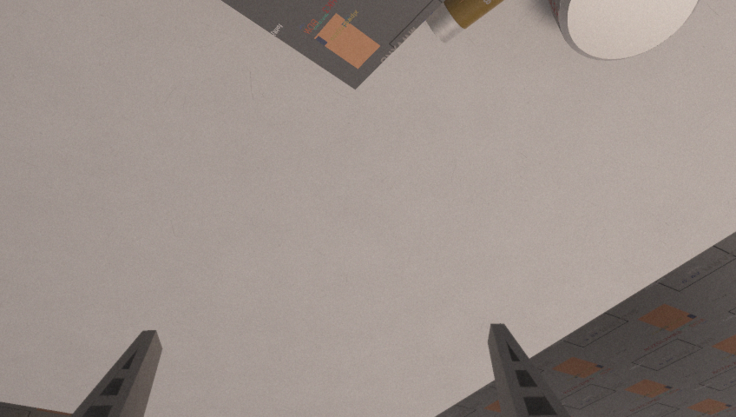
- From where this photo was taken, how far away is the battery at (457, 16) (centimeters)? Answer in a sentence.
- The camera sees the battery at (457, 16) at a depth of 36.1 cm.
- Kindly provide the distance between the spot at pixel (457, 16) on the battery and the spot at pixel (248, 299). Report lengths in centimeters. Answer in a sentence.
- A string stretched from the spot at pixel (457, 16) on the battery to the spot at pixel (248, 299) would measure 39.2 cm.
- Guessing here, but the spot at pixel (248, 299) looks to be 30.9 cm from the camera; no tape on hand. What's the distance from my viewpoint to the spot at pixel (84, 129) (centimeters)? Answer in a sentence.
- The range from the camera to the spot at pixel (84, 129) is 44.9 cm.
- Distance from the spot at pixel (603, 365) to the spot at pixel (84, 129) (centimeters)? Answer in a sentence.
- A string stretched from the spot at pixel (84, 129) to the spot at pixel (603, 365) would measure 213.7 cm.
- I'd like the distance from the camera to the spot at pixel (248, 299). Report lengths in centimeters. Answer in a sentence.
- The spot at pixel (248, 299) has a depth from the camera of 63.2 cm.
